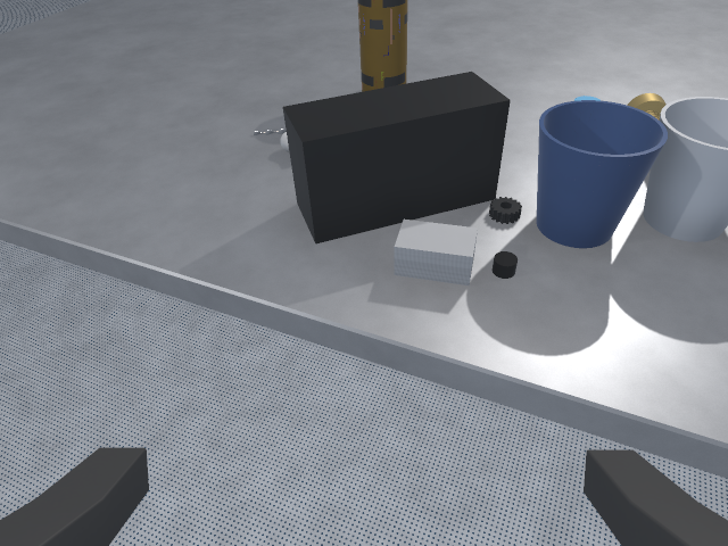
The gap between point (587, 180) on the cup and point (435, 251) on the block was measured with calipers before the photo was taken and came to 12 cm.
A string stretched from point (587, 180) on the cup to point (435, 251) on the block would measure 12 cm.
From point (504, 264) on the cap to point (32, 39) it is 90 cm.
